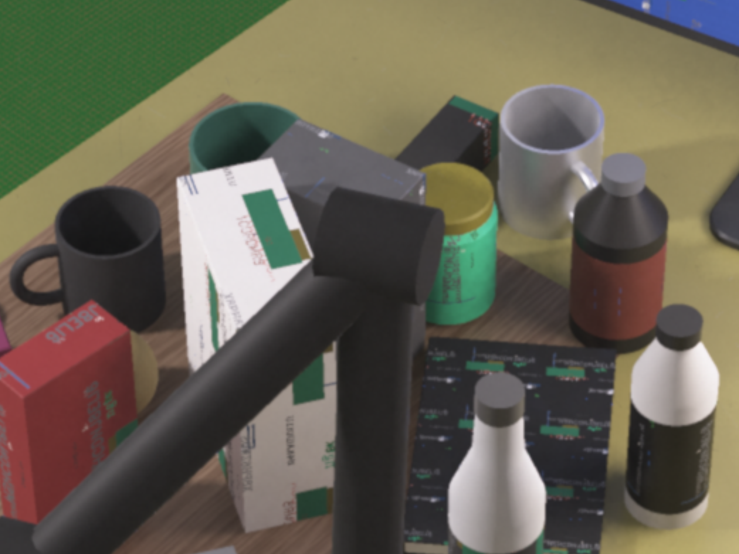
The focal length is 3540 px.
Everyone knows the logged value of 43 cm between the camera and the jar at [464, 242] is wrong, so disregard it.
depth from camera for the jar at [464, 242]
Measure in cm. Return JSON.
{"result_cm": 244}
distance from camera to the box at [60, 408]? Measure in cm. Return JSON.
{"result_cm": 224}
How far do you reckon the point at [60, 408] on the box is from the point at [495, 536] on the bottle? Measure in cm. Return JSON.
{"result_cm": 29}
